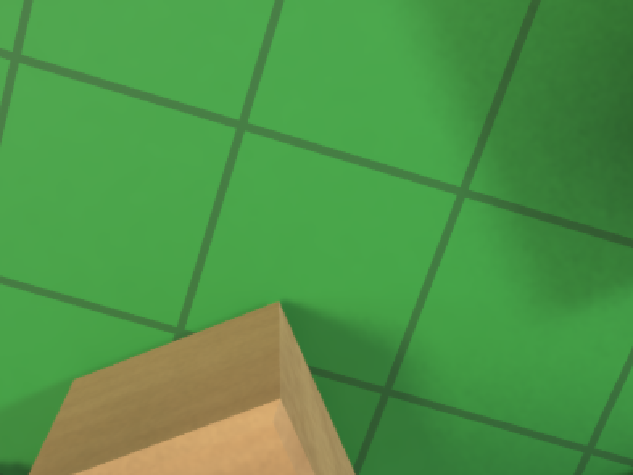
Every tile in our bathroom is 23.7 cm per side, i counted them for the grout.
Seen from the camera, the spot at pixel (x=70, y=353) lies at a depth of 10.9 cm.
